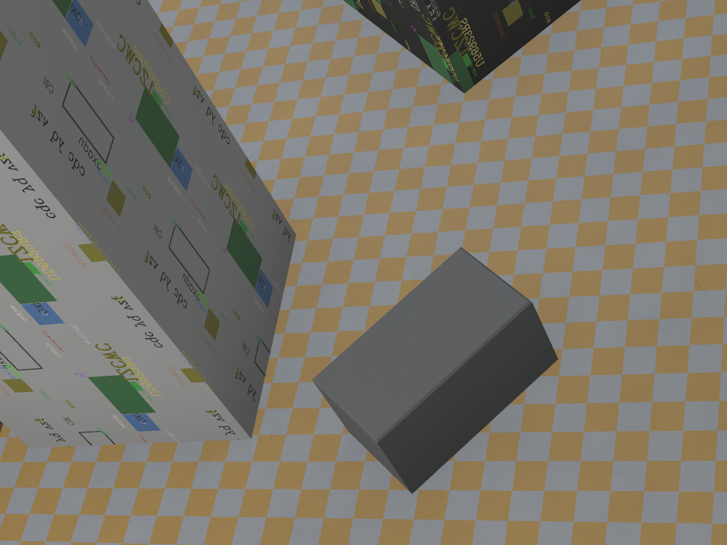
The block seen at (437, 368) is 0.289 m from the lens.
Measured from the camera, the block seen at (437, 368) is 0.289 m away.
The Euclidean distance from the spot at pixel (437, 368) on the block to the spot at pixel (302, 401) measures 0.045 m.
